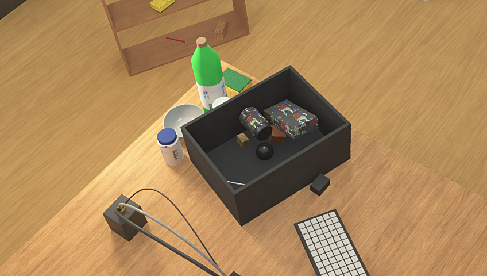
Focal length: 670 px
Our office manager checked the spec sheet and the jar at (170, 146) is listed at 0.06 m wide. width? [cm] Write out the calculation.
Real size = 6.0 cm, as given
No estimate is needed, so the answer is 6.0 cm.
